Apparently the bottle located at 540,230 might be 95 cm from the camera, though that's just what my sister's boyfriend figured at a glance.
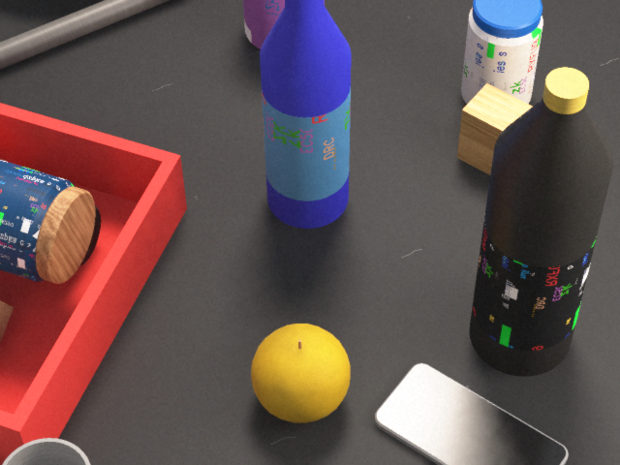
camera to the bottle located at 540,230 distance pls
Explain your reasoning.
Real size ≈ 8.5 cm
Edges: (486, 208), (596, 234)
Apparent size = √((596 - 486)² + (234 - 208)²) = 113 px
Focal length ≈ 1430 px
Depth = focal length × real size / apparent size = 1430 × 8.5 / 113 = 107.6 cm
